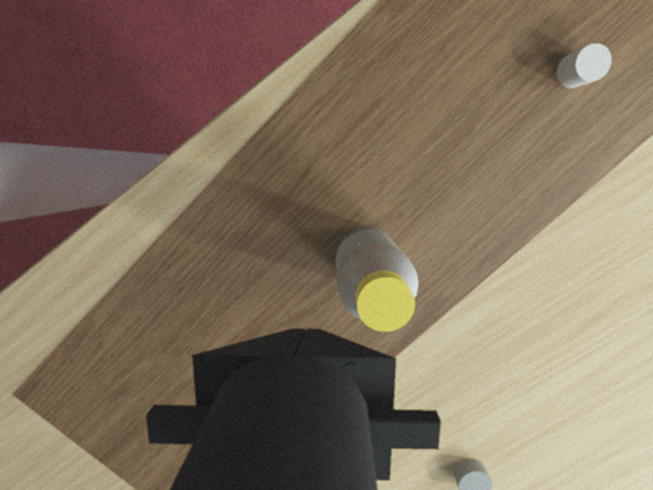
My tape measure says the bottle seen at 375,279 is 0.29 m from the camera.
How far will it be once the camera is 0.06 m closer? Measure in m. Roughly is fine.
That comes to 0.23 m.
